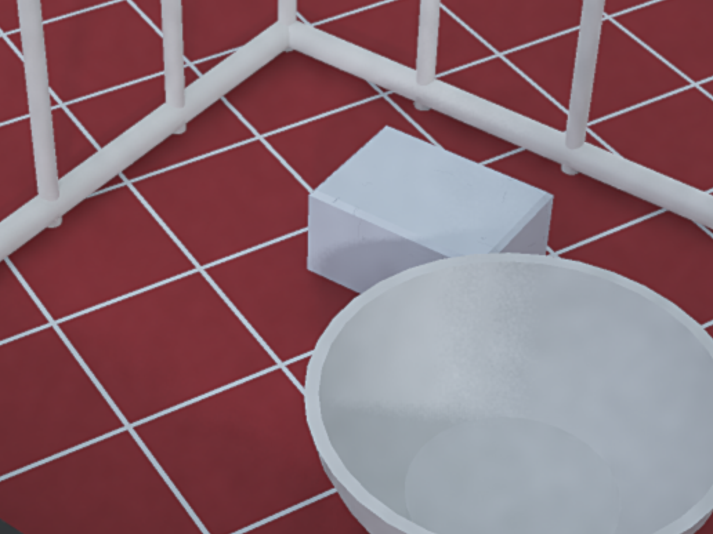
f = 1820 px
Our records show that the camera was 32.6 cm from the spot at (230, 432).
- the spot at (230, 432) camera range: 32.6 cm
